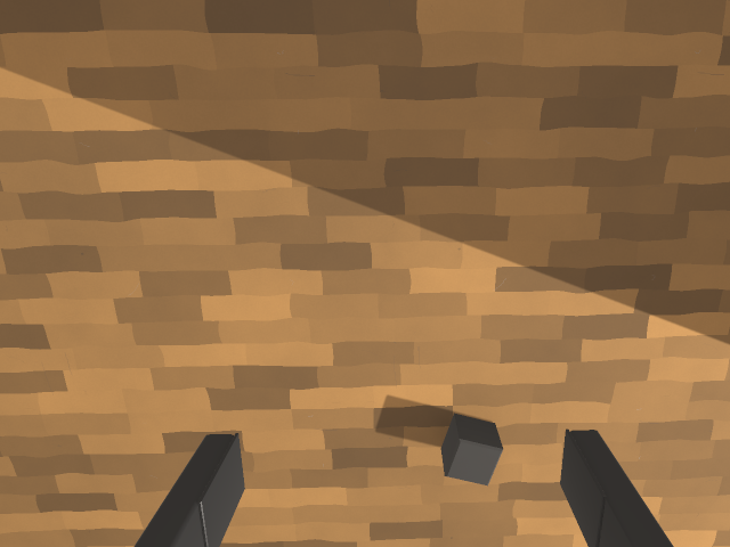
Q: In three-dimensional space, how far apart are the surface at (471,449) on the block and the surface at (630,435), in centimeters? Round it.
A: 10
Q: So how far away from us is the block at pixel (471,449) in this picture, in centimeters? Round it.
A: 25
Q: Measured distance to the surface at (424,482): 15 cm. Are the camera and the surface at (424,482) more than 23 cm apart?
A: No.
